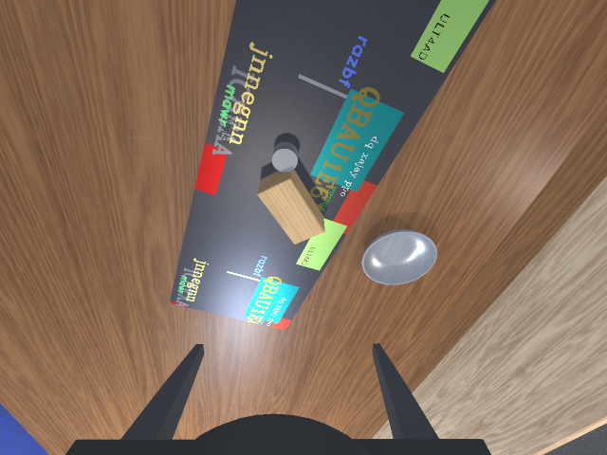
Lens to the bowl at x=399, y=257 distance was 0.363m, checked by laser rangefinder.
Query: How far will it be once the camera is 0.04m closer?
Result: 0.323m
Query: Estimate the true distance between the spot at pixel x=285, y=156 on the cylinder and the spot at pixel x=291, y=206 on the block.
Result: 0.046m
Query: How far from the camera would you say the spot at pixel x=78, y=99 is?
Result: 0.255m
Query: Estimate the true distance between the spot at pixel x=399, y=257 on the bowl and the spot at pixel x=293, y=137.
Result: 0.189m
